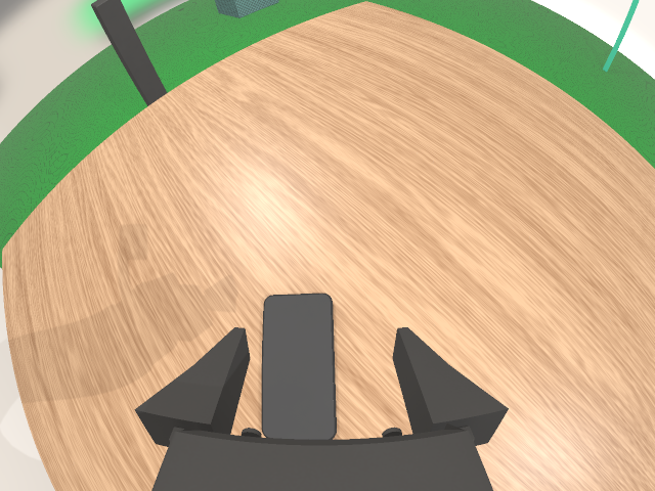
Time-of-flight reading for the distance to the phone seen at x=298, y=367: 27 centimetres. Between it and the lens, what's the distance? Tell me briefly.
Using the given value, 27 centimetres.

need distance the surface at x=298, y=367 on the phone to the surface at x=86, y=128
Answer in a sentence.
It comes to 238.6 centimetres.

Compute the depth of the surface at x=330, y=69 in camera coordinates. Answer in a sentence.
It's 49.4 centimetres away.

